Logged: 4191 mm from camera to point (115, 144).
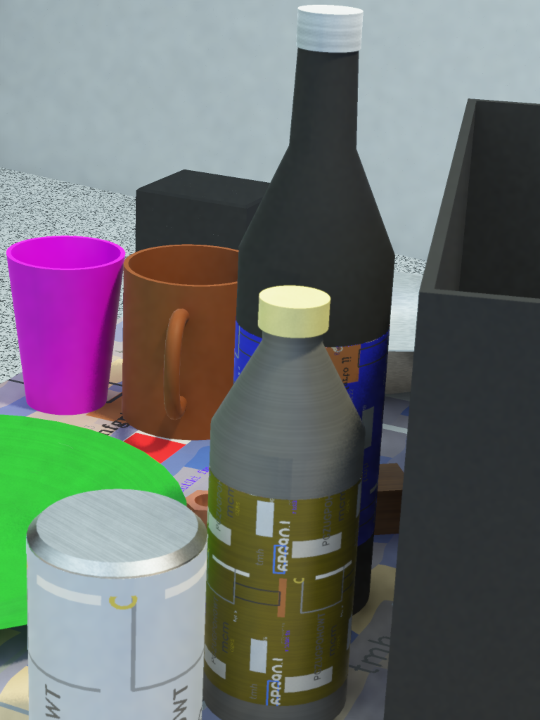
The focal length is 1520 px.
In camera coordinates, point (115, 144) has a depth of 4191 mm.
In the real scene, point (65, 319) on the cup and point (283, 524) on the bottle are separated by 399 mm, point to point.
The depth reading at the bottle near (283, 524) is 684 mm.
